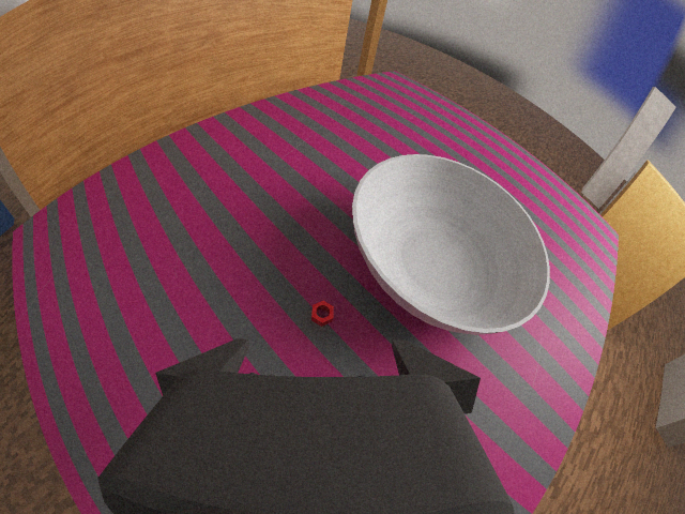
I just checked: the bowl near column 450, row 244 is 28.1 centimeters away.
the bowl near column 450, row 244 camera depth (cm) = 28.1
